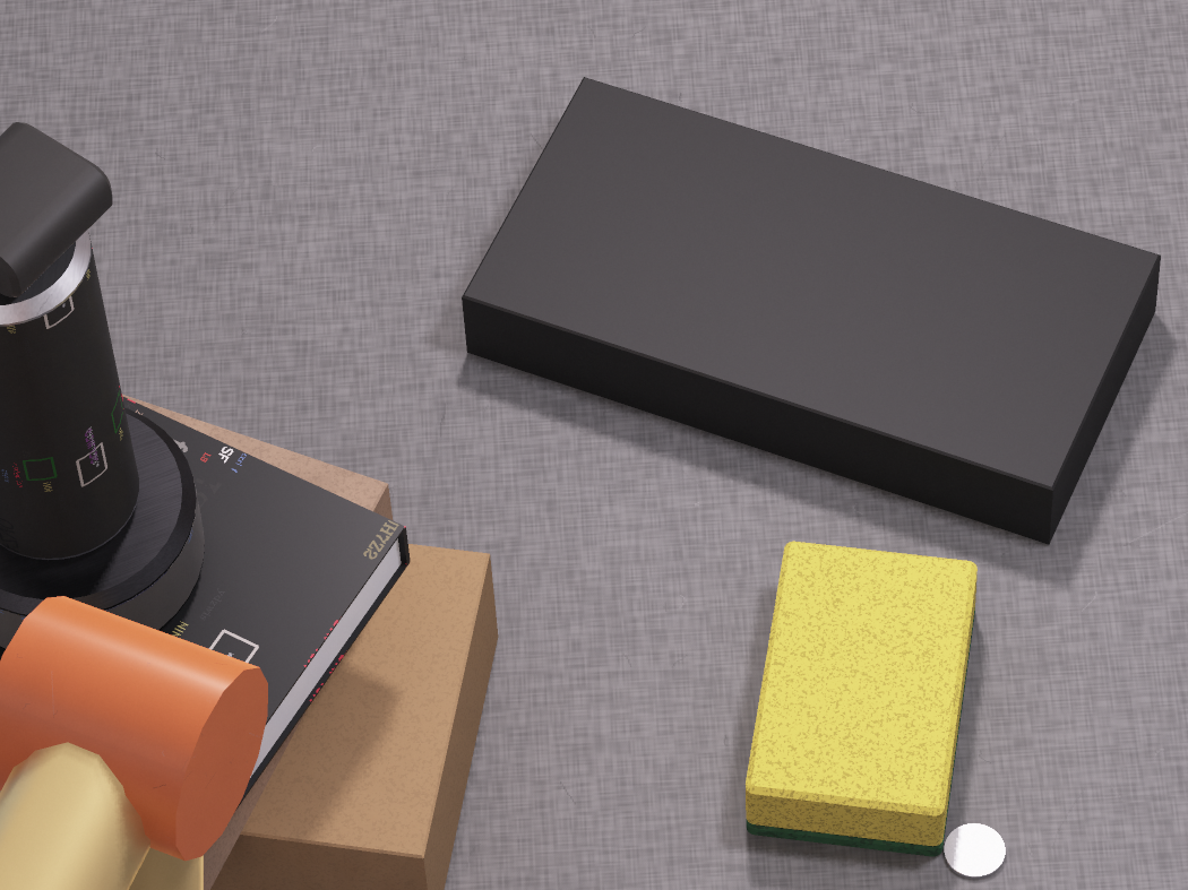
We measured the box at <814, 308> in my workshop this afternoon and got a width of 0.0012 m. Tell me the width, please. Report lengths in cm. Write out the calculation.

0.0012 m can't be right, so I'll go by the picture.
Distance ≈ 171.8 cm
Opposite edges: (760, 449), (856, 160)
Span in pixels = √((856 - 760)² + (449 - 160)²) = 305 px
Focal length ≈ 4770 px
Actual span = distance · span in pixels / focal length = 171.8 · 305 / 4770 = 11.0 cm
